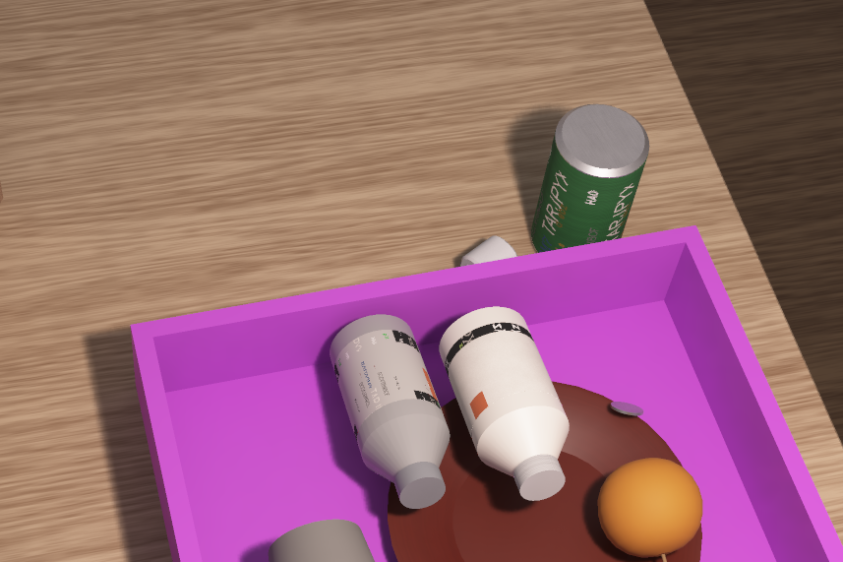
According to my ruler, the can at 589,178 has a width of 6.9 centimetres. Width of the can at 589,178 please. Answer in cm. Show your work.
Actual size = 6.9 cm, as given
Answer: 6.9 cm
